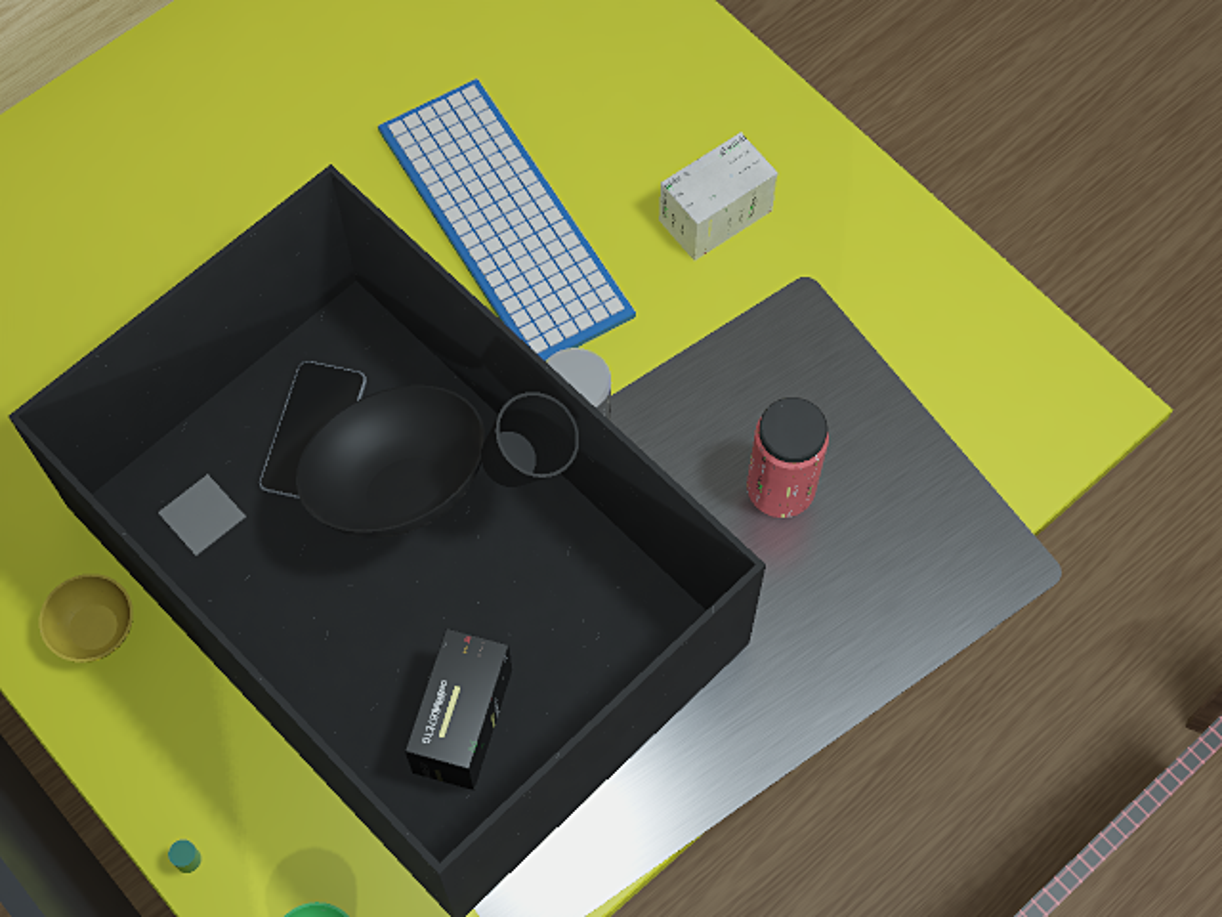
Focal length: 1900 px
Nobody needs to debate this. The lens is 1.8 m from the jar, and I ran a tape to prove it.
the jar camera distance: 1.8 m
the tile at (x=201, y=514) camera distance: 1.92 m
